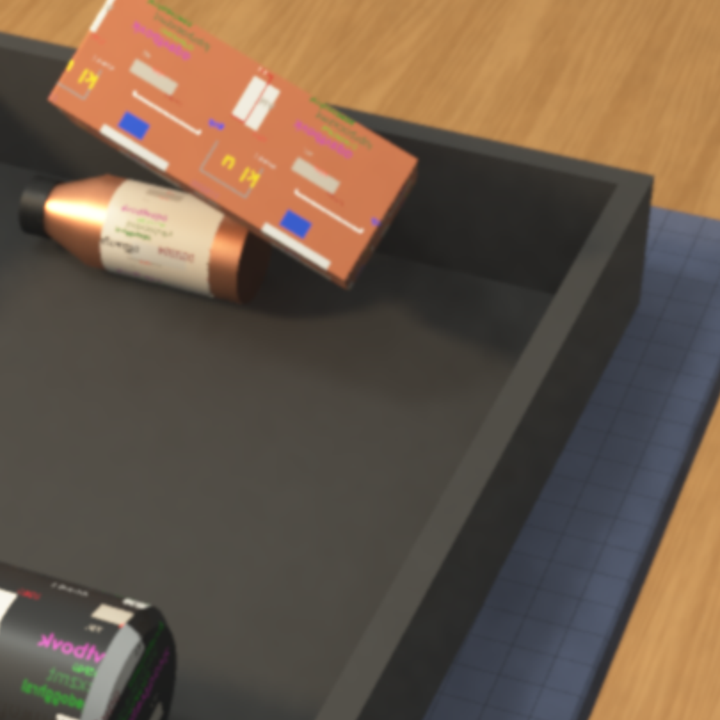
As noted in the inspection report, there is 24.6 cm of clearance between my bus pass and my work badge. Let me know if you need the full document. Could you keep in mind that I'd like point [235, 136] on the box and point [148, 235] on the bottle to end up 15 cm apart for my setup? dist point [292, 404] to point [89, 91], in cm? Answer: 17.6
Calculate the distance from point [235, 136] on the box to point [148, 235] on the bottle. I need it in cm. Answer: 11.9
